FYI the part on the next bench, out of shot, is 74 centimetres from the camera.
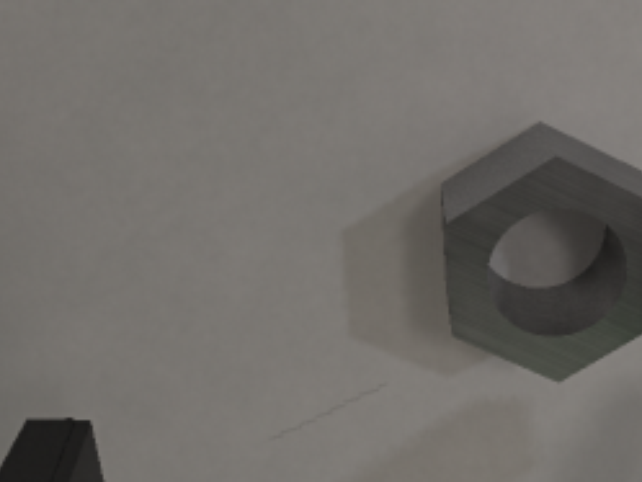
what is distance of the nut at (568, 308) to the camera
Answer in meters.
0.141 meters.

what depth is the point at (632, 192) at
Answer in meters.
0.128 meters.

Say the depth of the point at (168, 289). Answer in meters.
0.15 meters.

